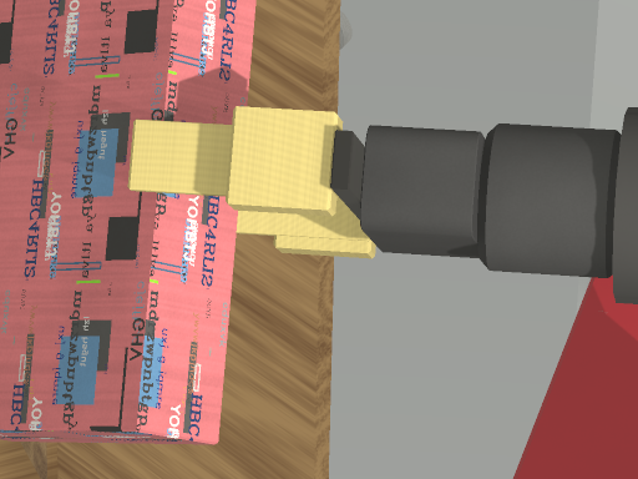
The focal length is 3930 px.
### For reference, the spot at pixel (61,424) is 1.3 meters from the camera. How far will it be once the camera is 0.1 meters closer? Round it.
It works out to 1.2 meters.

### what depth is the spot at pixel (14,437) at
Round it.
It's 1.3 meters away.

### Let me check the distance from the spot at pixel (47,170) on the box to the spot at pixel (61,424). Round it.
I get 0.1 meters.

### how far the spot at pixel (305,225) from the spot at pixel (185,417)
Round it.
0.1 meters

